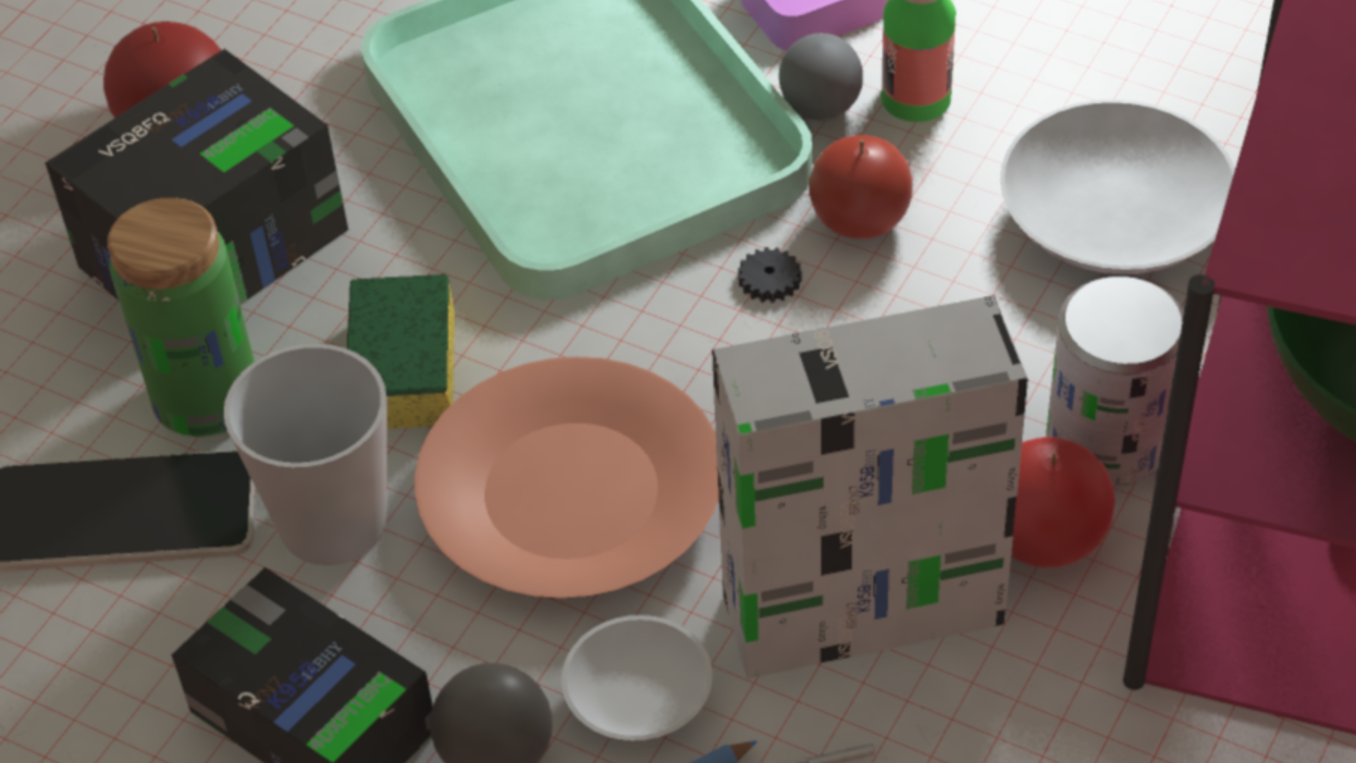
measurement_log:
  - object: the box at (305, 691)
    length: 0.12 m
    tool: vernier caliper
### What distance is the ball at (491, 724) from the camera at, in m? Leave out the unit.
1.26

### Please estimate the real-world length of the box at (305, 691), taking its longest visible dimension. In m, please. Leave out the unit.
0.12

